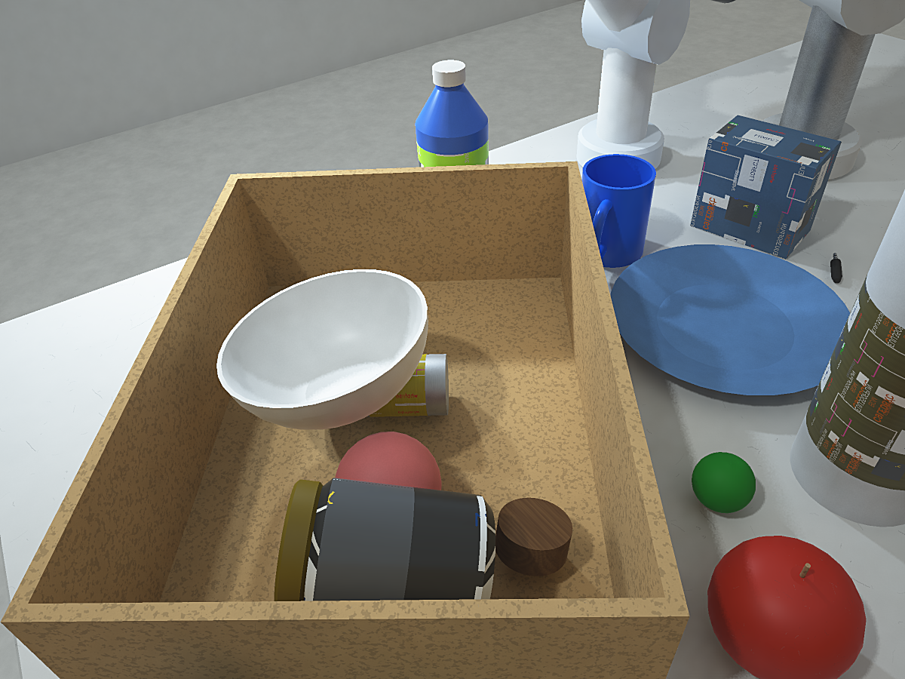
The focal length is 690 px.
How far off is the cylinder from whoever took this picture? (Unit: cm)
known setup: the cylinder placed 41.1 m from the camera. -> I think there's been a mix-up: it looks like 41.1 centimeters, not 41.1 m.
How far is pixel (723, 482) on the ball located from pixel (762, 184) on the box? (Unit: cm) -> 33.1 centimeters
